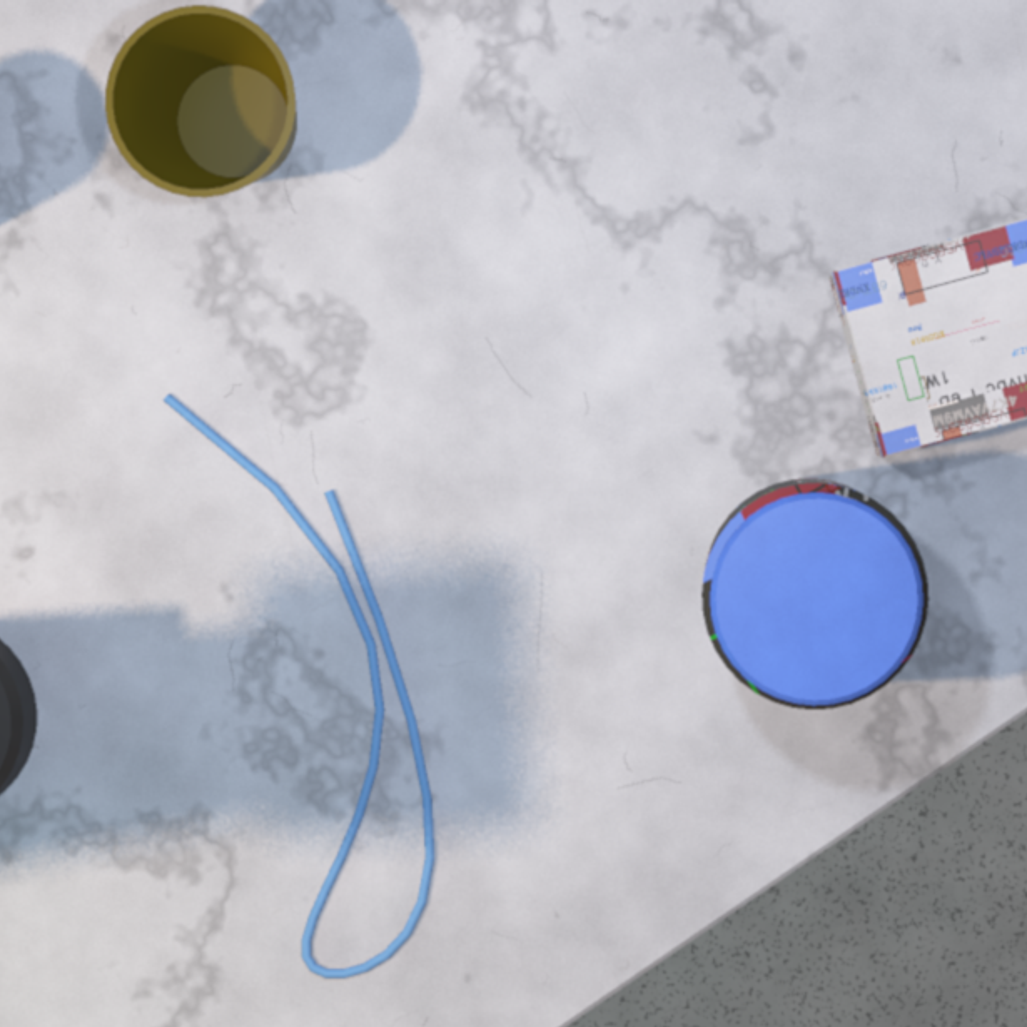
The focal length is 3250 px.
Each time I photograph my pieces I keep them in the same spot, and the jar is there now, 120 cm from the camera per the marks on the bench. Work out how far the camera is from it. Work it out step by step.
Distance ~ 120.0 cm (given)
No estimate is needed, so the answer is 120.0 cm.
